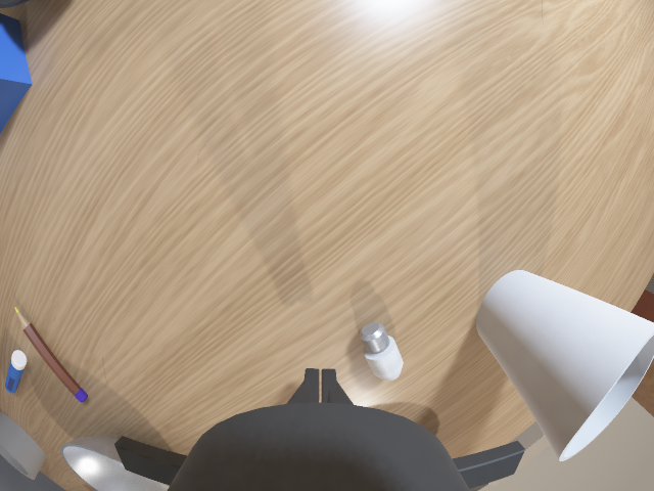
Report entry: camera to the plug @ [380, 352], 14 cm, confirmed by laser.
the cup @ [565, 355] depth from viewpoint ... 8.5 cm.
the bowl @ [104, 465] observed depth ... 16.5 cm.
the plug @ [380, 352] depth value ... 14 cm.
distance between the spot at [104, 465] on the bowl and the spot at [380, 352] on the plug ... 31.9 cm.
